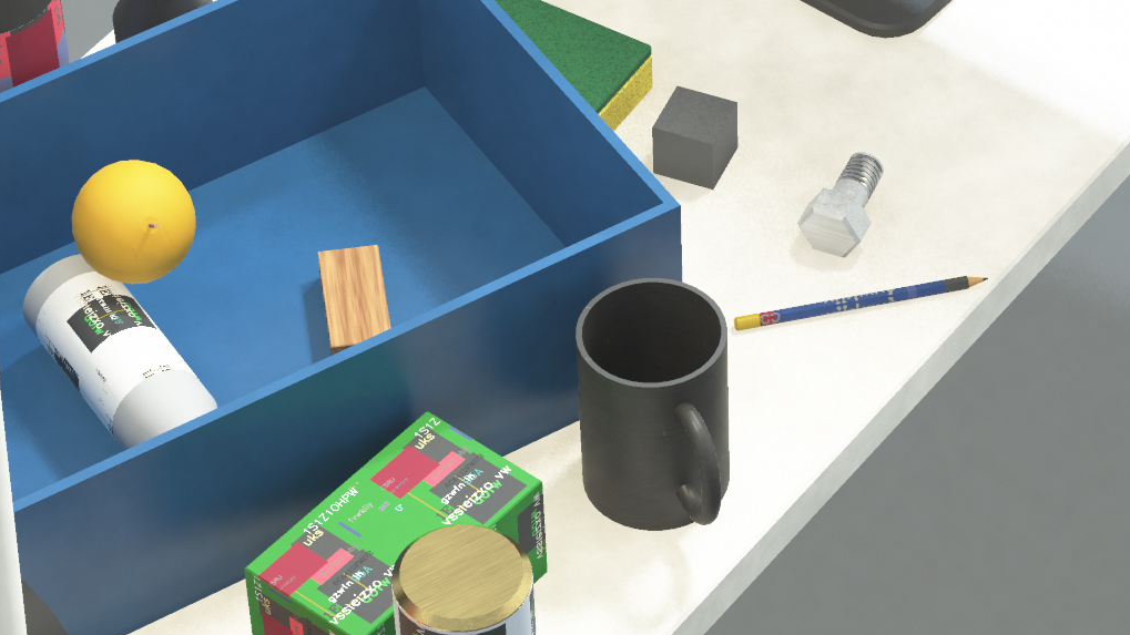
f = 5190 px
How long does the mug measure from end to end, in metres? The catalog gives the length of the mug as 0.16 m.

0.16 m

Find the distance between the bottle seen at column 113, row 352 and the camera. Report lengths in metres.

3.3 m

